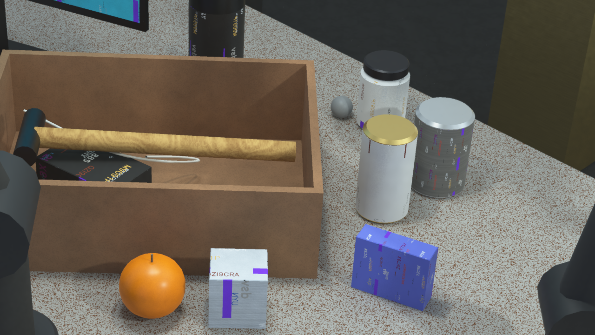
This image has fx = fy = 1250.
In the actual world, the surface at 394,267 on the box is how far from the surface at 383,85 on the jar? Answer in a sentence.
I'd say 346mm.
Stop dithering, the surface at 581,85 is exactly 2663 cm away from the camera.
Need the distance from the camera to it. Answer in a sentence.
Roughly 2663mm. The 2663 cm figure must have the wrong number or unit.
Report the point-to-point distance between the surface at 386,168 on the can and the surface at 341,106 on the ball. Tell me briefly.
About 250mm.
